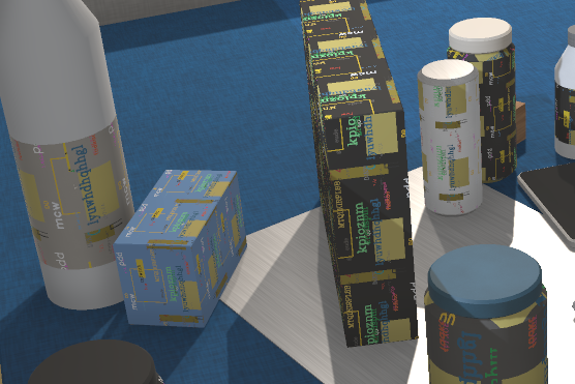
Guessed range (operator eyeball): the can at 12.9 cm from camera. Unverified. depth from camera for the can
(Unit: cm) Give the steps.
Physical size ~ 14.0 cm
Edge pixels: (447, 59), (453, 216)
Size in the image = sqrt((453 - 447)**2 + (216 - 59)**2) = 157 px
Focal length ~ 1290 px
Distance from the camera = focal length * physical size / size in the image = 1290 * 14.0 / 157 = 115.0 cm
